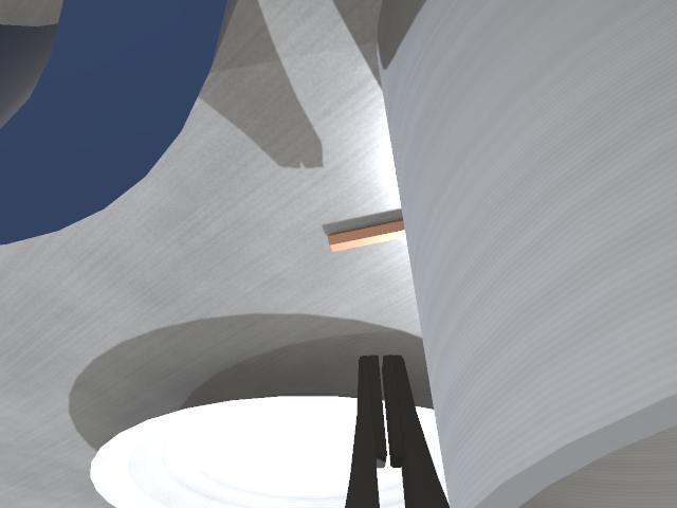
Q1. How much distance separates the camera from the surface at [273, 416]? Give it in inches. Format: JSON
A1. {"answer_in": 8.3}

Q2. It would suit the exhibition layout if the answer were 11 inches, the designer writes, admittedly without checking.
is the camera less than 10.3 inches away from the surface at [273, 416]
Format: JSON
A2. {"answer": true}

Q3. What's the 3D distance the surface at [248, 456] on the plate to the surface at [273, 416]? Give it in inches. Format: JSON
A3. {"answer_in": 1.9}

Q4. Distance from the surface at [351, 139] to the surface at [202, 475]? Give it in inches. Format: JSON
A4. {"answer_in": 8.6}

